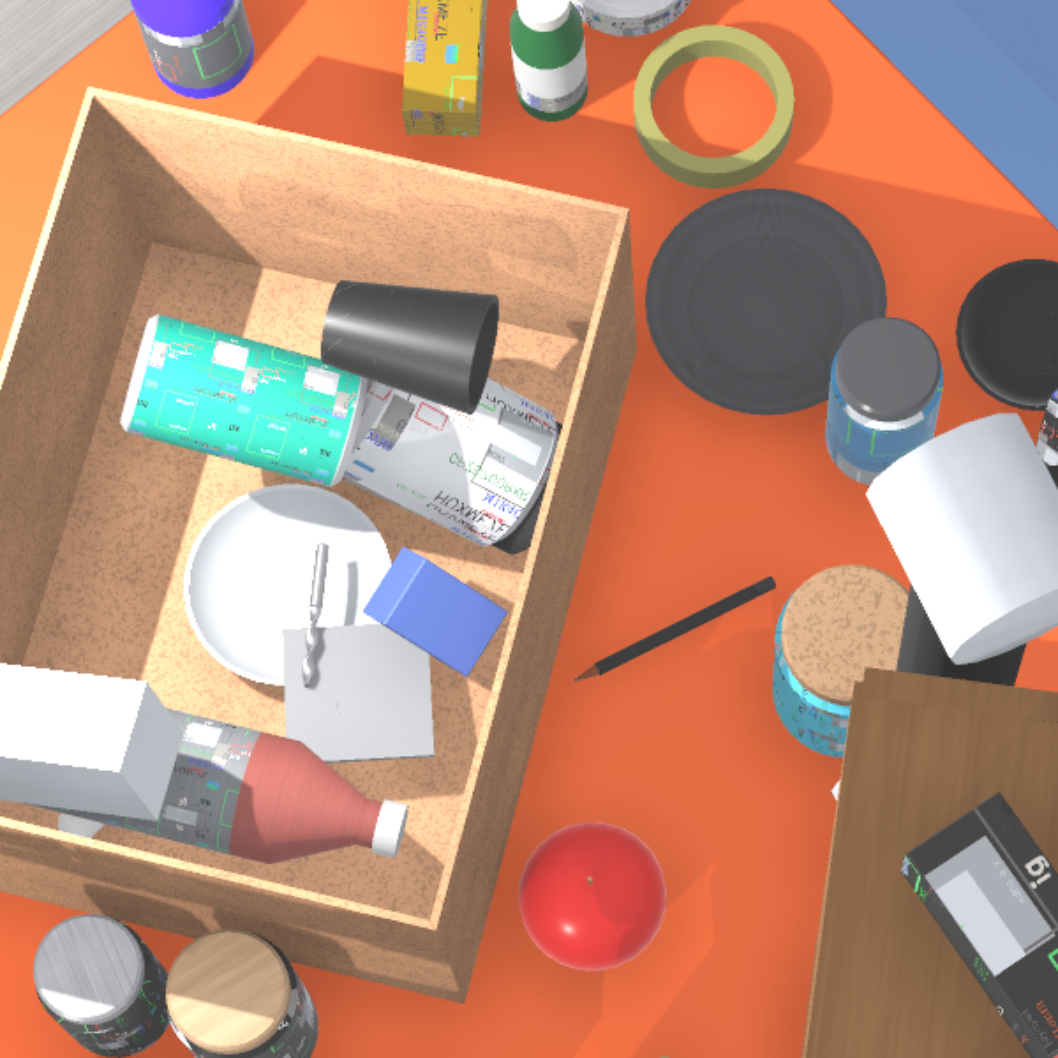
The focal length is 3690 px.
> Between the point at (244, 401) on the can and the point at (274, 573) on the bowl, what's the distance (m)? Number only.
0.19
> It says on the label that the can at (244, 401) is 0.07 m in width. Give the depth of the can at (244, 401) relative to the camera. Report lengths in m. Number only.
2.11
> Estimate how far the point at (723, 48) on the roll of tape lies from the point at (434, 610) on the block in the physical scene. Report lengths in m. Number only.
0.43
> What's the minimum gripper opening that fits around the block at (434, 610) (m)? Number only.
0.05
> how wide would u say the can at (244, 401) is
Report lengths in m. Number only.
0.07
